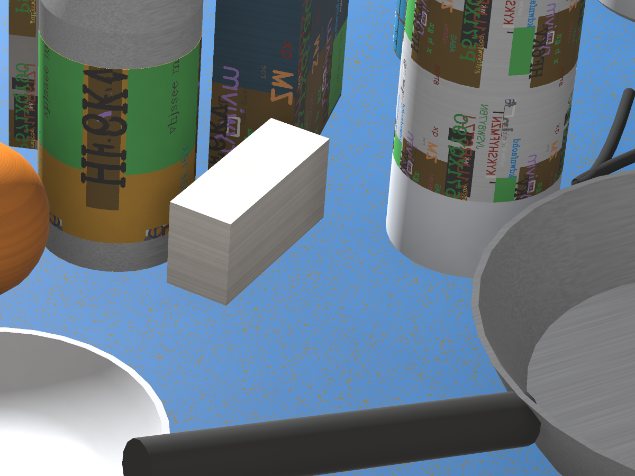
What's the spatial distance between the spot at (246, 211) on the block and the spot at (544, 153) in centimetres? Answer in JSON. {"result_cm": 13.2}
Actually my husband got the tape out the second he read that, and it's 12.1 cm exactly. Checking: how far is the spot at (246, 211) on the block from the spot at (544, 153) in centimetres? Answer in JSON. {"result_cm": 12.1}
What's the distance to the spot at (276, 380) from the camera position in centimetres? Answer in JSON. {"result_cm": 102.7}
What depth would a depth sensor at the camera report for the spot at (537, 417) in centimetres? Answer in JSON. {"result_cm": 95.7}
